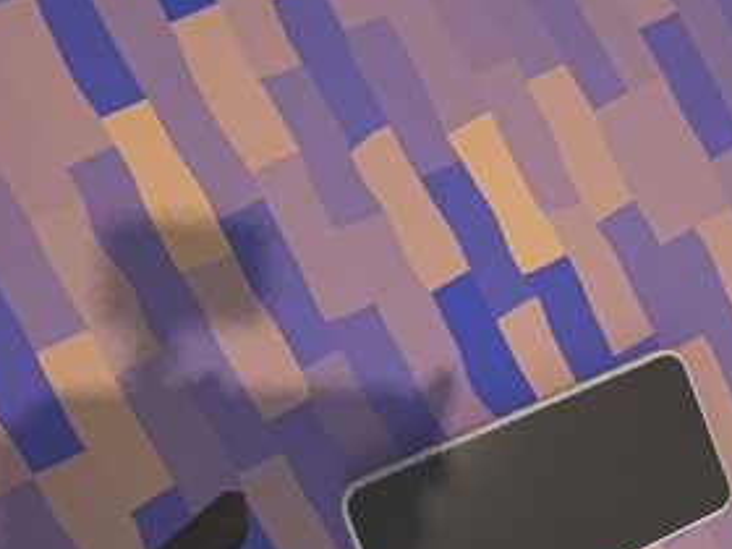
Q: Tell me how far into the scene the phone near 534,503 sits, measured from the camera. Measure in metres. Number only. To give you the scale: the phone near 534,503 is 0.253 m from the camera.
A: 0.253
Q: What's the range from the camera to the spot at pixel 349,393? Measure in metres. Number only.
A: 0.258
